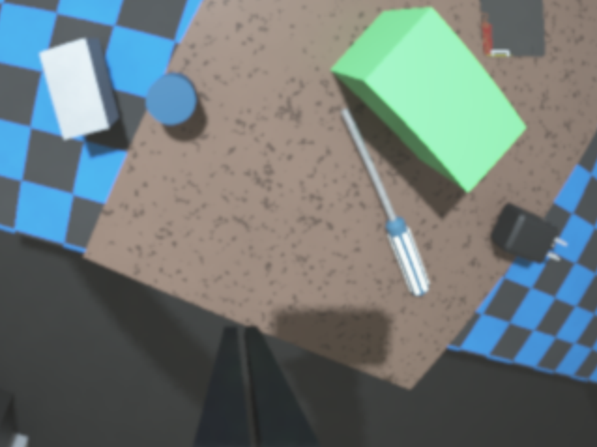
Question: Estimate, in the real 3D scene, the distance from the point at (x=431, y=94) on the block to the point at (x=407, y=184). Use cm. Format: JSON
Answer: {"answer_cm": 9.5}

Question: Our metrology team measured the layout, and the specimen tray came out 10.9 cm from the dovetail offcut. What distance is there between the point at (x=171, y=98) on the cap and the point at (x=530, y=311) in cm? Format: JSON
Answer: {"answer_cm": 33.9}

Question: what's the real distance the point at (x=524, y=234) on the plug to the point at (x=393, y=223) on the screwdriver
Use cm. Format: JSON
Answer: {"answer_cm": 10}

